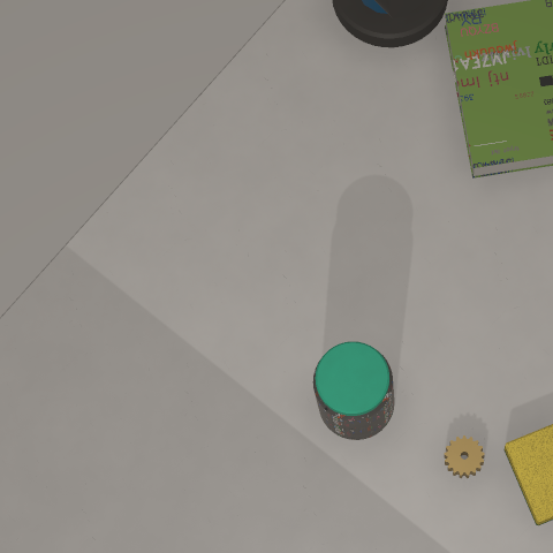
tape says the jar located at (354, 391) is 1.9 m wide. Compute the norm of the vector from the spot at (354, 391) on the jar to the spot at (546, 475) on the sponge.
about 0.24 m
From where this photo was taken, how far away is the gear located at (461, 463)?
about 2.08 m
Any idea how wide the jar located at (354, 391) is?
Roughly 0.08 m. The 1.9 m figure must have the wrong number or unit.
